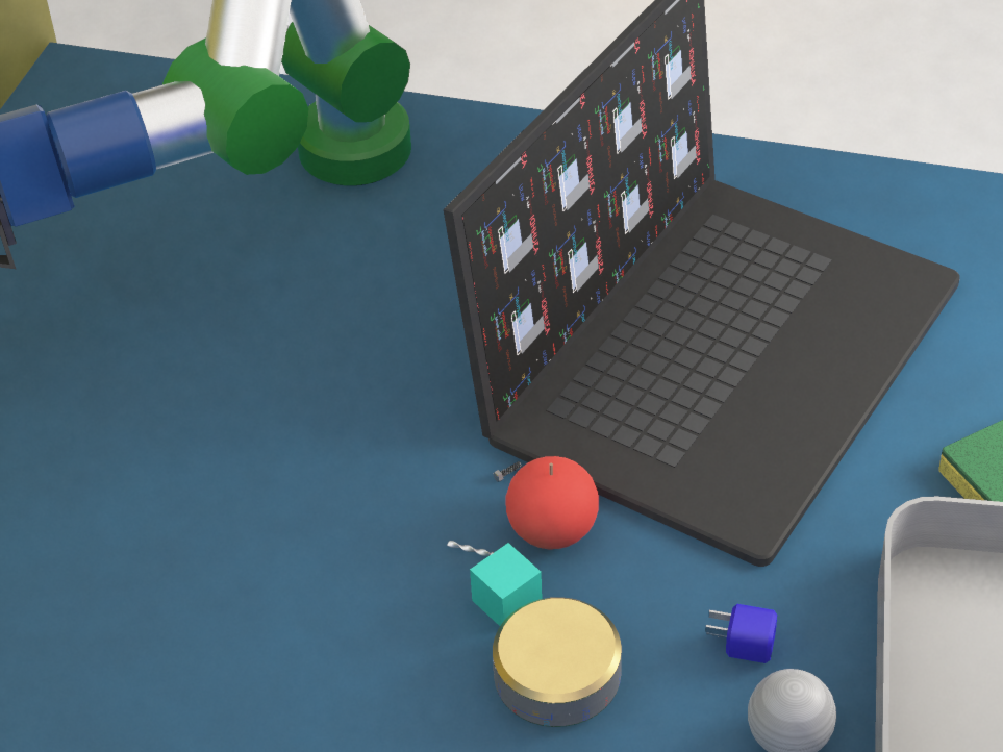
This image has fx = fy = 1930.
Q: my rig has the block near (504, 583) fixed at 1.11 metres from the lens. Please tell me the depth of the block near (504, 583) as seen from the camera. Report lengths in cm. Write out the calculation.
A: Distance = 111.0 cm (your figure)
Answer: 111.0 cm
